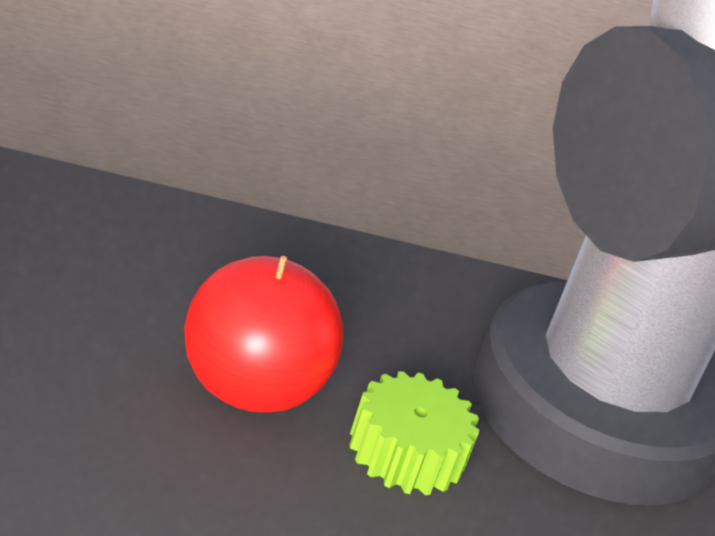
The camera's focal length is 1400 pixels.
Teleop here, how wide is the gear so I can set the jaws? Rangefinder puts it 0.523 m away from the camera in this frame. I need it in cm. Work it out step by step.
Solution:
Depth ≈ 52.3 cm (given)
Opposite edges: (356, 414), (470, 452)
Size in the image = √((470 - 356)² + (452 - 414)²) = 120 px
True size = depth × size in the image / focal length = 52.3 × 120 / 1400 = 4.5 cm
